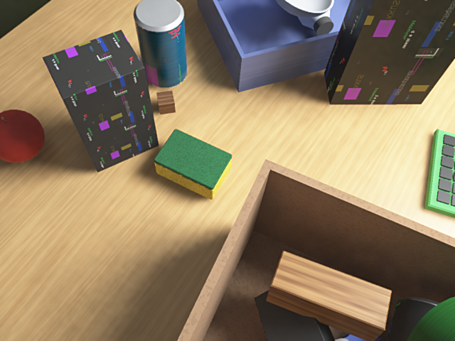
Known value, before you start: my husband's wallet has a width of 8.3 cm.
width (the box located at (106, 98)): 9.1 cm.
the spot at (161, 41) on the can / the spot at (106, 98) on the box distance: 13.9 cm.
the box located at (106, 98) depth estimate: 47 cm.
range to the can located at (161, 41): 56.4 cm.
